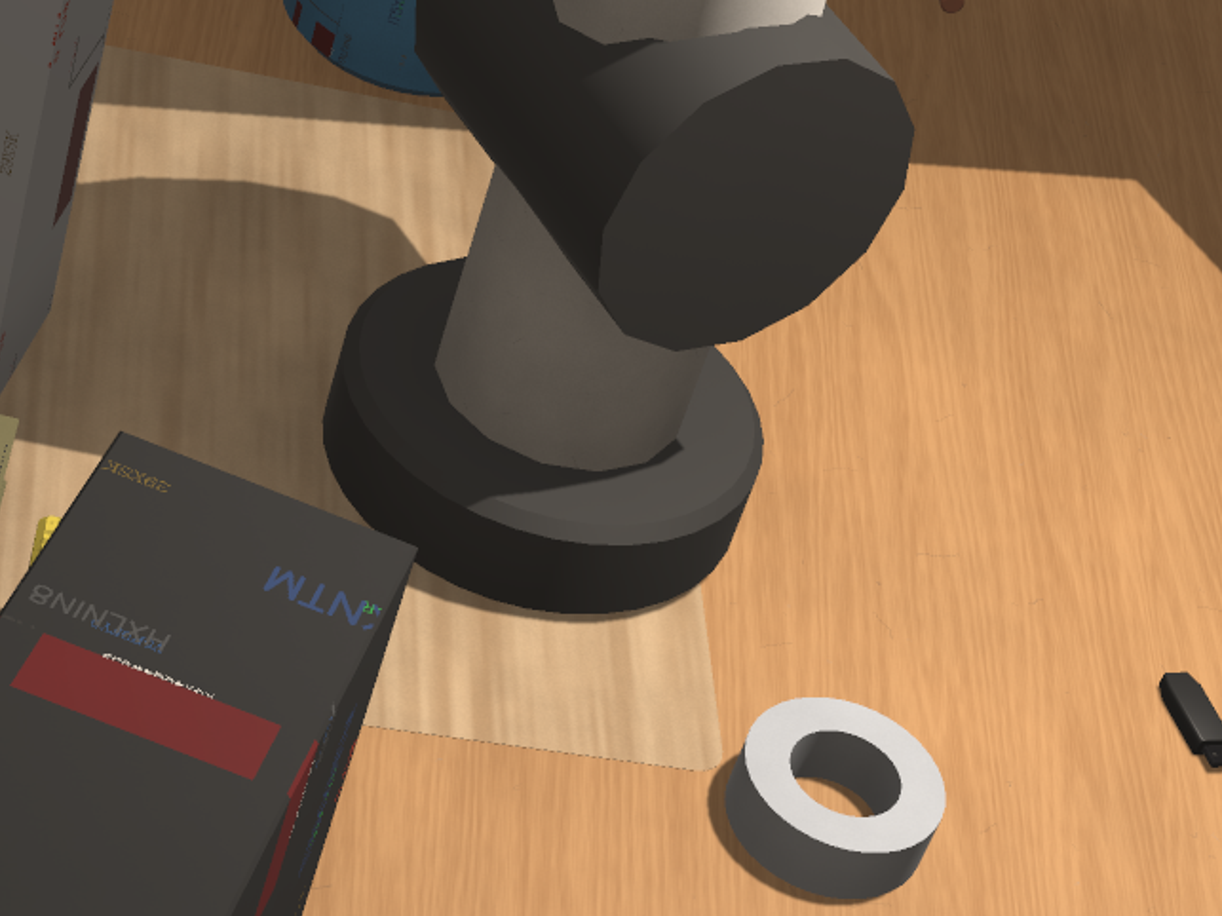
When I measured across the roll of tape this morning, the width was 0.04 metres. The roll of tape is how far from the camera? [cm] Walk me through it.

Physical span = 4.0 cm (your figure)
Opposite edges: (742, 752), (928, 845)
Apparent span = √((928 - 742)² + (845 - 752)²) = 208 px
Focal length ≈ 3240 px
Distance = focal length · physical span / apparent span = 3240 · 4.0 / 208 = 62.3 cm
